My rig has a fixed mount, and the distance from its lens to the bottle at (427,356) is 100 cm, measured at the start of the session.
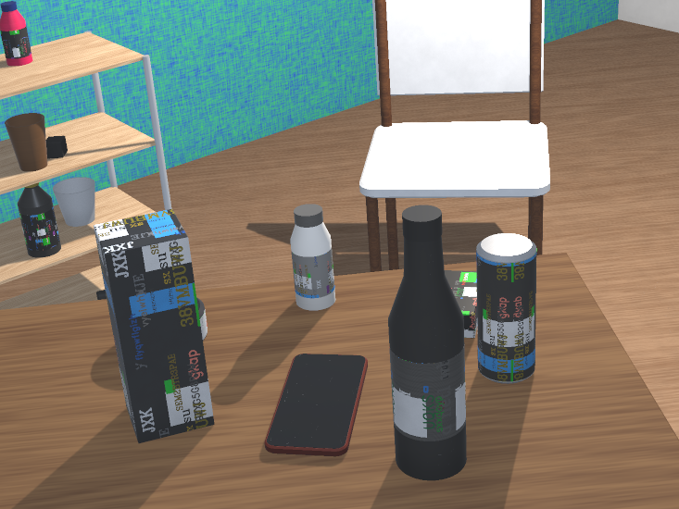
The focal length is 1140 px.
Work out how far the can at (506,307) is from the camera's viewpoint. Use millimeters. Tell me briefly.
1148 mm from the camera.

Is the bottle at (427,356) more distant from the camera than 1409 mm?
no

